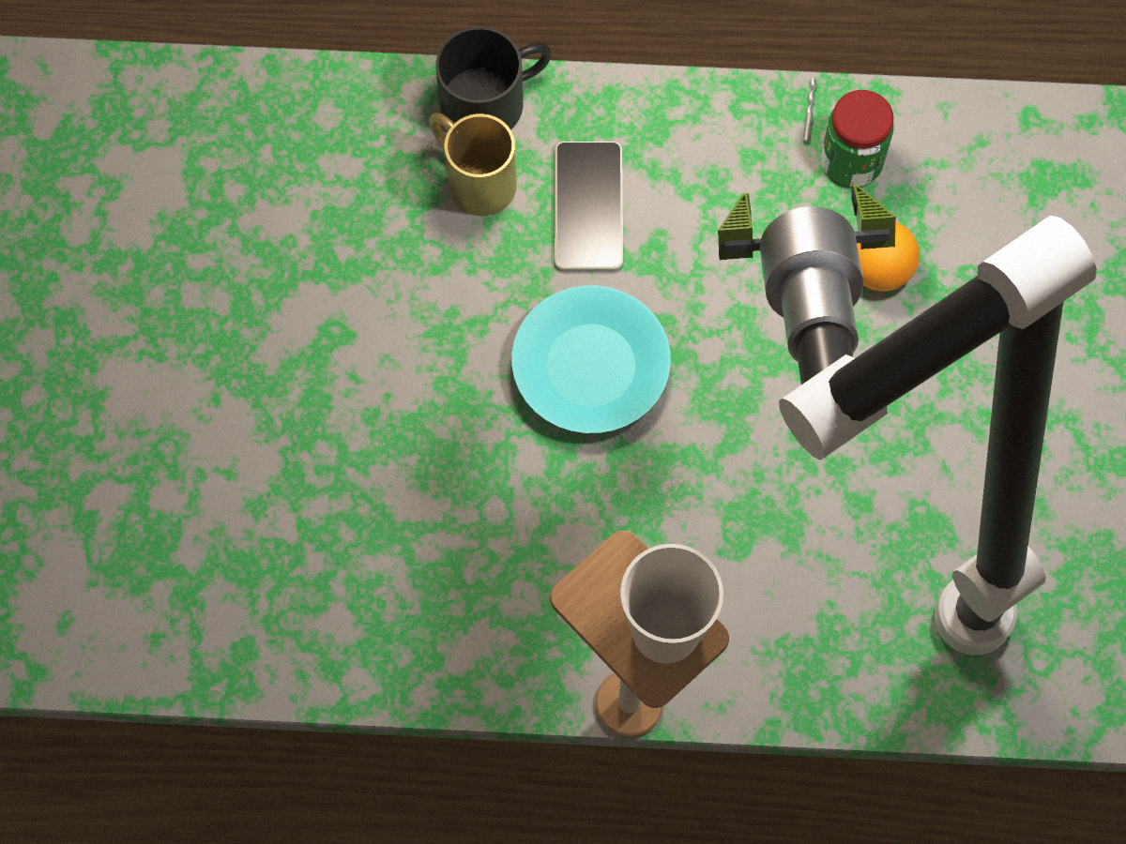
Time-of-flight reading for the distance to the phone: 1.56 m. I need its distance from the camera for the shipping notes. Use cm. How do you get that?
Depth ≈ 156.0 cm (given)
Answer: 156.0 cm
